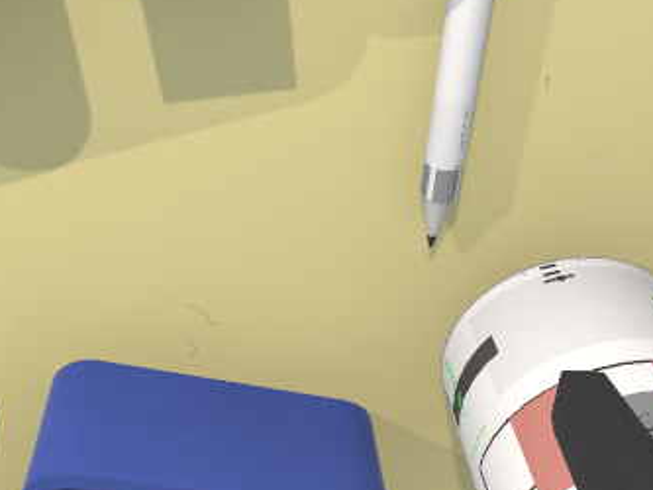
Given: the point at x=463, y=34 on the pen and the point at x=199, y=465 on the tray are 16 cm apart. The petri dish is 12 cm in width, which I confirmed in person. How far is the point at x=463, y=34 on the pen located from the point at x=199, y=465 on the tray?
16 cm
